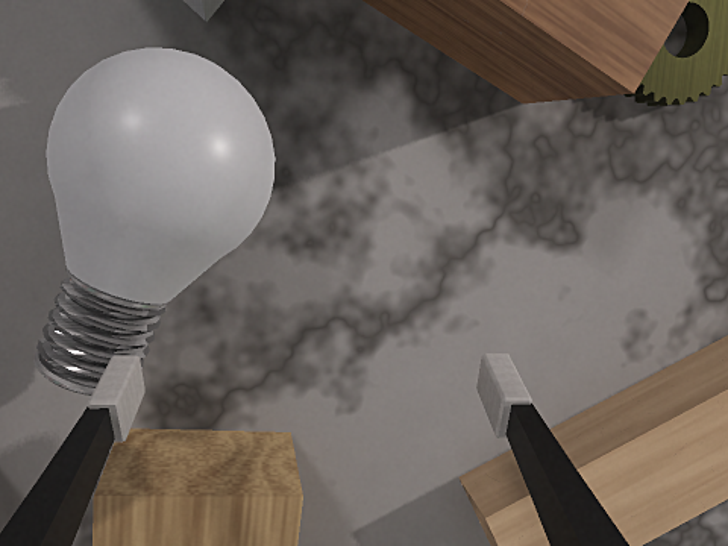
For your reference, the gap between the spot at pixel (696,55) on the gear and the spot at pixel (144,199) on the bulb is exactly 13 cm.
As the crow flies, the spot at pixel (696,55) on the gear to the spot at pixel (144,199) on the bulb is 13 cm.
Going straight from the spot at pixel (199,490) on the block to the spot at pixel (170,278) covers 5 cm.
